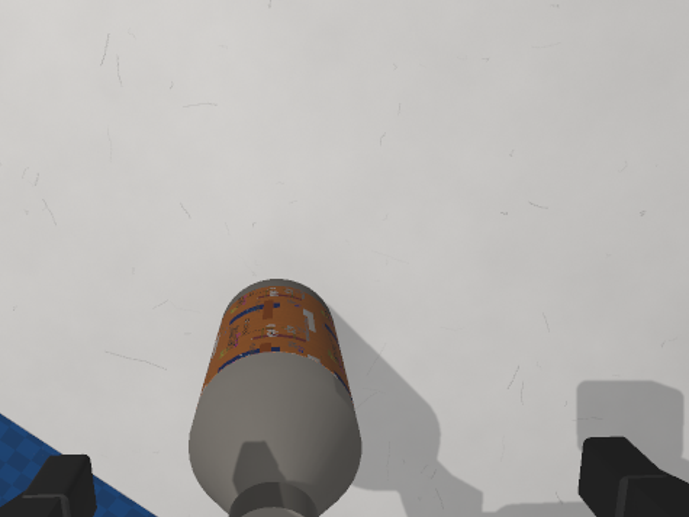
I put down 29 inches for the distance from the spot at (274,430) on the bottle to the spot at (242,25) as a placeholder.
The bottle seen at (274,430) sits 8 inches from the camera.
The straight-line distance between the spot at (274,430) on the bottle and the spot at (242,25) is 8 inches.
